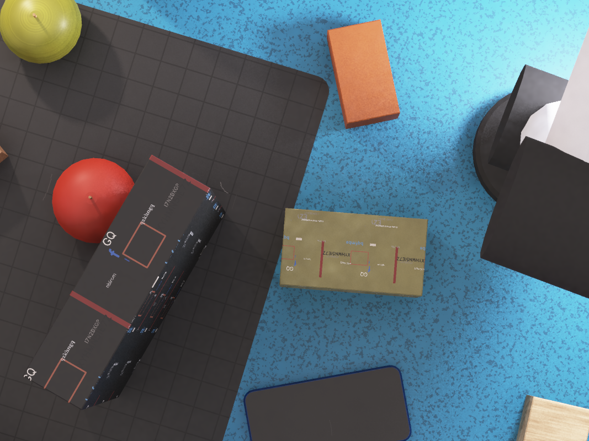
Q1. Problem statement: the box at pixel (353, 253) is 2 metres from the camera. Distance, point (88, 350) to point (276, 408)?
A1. 0.39 metres

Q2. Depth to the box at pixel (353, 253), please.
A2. 2 metres

